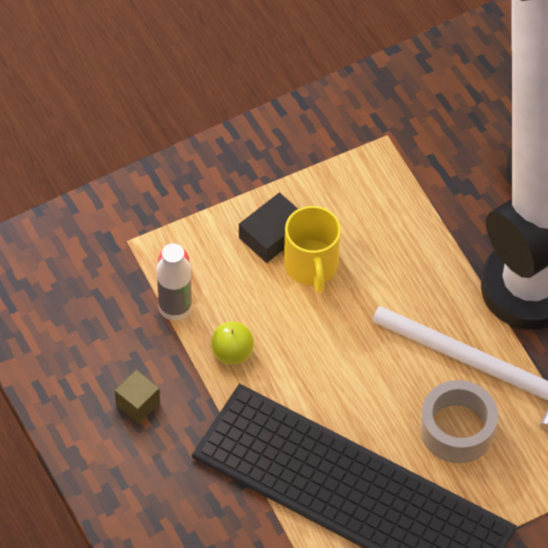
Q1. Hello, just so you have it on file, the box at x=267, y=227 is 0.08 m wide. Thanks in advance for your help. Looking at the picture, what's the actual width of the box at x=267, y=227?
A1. 0.08 m.

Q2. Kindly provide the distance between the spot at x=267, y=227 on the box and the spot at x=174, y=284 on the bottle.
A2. 0.18 m.

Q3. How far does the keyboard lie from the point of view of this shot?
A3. 2.77 m.

